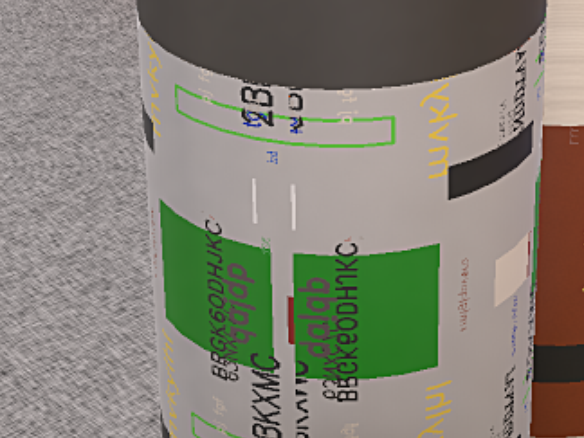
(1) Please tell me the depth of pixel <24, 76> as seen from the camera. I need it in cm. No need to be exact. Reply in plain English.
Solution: Maybe 272 cm.
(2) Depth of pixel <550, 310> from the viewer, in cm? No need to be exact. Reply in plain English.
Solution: Its depth is about 51 cm.
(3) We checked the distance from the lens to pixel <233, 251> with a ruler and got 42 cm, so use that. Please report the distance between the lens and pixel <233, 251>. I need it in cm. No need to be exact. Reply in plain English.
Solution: According to the information above, 42 cm.
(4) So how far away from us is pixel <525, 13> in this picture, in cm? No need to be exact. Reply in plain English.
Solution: The depth is 41 cm.
